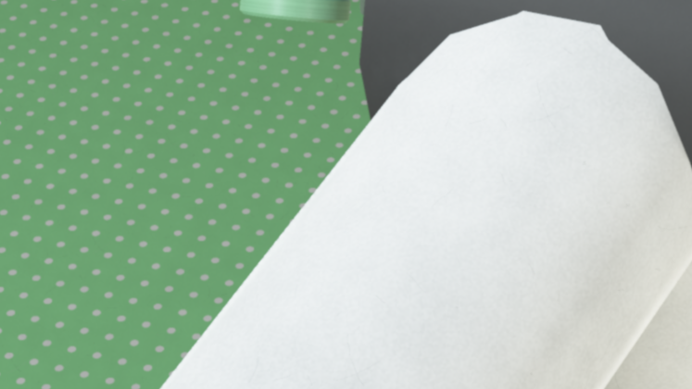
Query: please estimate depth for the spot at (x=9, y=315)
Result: 2146 mm
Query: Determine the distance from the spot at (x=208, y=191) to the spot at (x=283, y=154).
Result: 110 mm
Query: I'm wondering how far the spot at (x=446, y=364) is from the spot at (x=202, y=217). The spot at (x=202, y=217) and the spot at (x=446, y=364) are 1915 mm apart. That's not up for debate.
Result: 1915 mm
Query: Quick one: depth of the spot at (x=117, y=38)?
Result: 2551 mm
